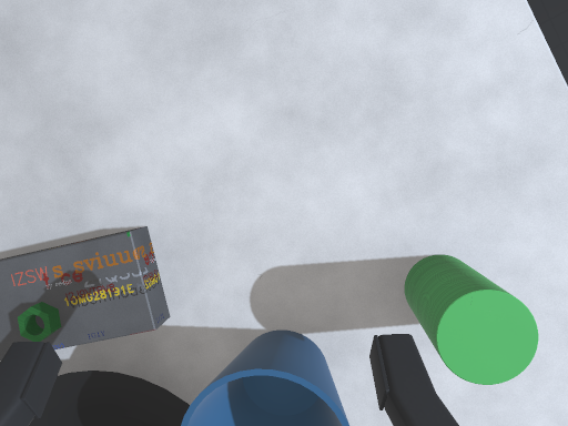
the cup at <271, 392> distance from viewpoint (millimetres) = 279
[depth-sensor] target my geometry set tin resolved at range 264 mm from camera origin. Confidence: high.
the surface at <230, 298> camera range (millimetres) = 280
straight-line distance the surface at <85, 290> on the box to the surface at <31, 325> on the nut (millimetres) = 39
